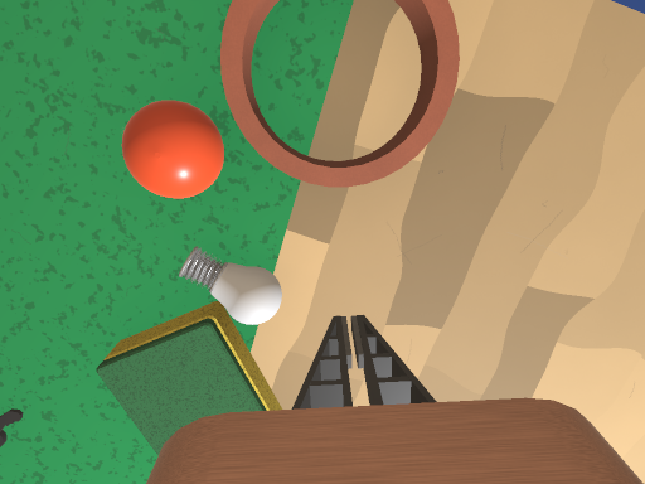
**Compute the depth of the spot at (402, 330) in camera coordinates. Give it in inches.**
around 8.5 inches

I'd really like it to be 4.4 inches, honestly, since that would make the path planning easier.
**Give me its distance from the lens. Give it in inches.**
around 8.5 inches

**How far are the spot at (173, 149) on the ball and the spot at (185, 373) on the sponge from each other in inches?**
around 4.3 inches

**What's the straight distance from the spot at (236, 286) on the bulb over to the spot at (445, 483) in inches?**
around 5.2 inches

